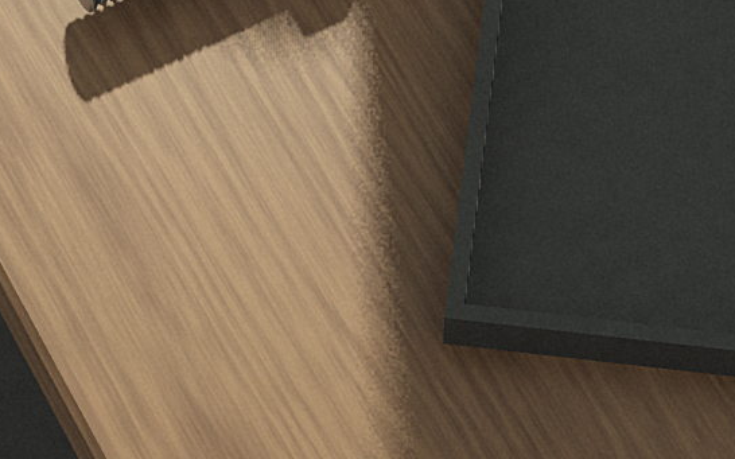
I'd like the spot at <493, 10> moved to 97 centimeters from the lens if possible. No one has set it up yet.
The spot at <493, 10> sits 71 centimeters from the camera.
